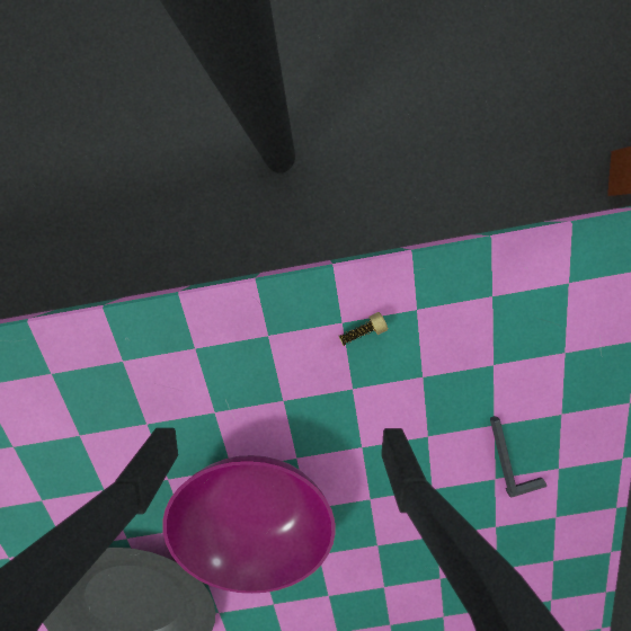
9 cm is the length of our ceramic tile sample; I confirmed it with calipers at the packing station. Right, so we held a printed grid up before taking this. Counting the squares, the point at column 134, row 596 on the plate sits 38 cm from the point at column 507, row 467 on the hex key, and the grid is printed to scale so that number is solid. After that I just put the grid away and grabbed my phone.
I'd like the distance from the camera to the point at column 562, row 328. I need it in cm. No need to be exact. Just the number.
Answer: 24
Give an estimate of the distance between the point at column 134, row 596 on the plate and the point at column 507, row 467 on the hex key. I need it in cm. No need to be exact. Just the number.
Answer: 38
